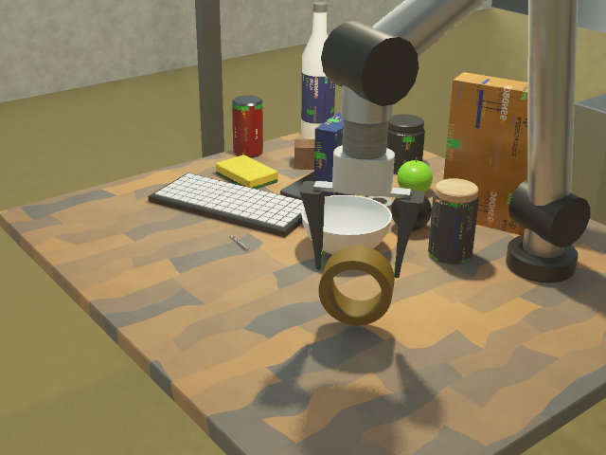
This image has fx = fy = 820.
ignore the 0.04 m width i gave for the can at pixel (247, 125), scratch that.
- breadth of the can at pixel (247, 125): 0.06 m
